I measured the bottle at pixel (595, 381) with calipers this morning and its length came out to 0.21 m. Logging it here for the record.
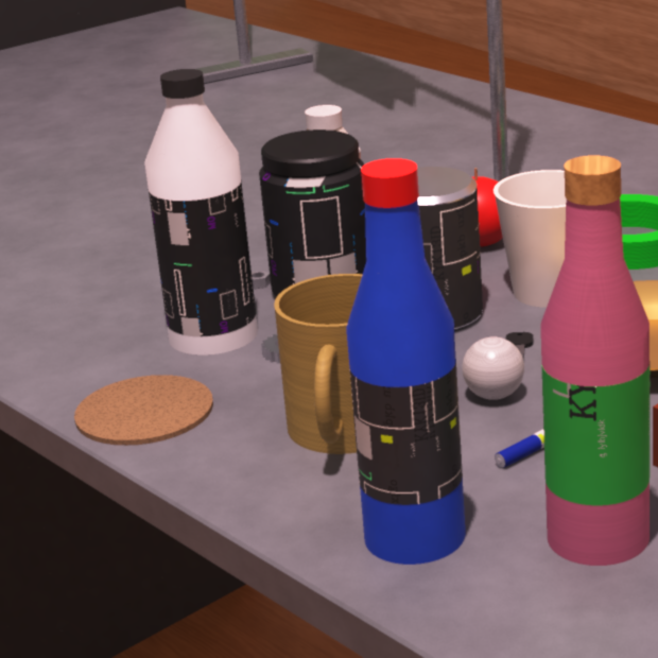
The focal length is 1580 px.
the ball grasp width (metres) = 0.037
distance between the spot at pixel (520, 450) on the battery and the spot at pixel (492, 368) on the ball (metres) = 0.068
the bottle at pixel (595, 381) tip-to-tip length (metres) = 0.21
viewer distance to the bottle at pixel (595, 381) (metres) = 0.759
